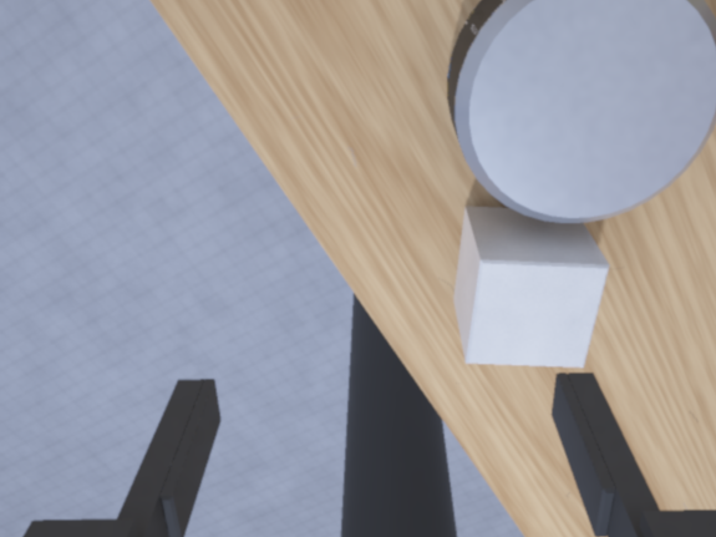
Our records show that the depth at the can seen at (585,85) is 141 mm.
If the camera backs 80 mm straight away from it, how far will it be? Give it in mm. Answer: 221 mm
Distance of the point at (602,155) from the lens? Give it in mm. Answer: 149 mm
